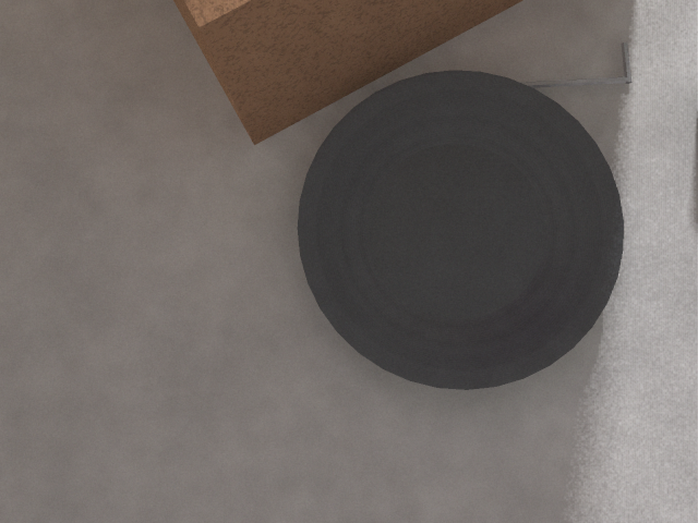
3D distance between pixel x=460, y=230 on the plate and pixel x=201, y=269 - 0.168 meters
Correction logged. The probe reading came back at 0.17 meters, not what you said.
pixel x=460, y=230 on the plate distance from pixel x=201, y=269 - 0.17 meters
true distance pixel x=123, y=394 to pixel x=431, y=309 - 0.203 meters
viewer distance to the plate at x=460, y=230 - 0.483 meters
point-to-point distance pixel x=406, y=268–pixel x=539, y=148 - 0.116 meters
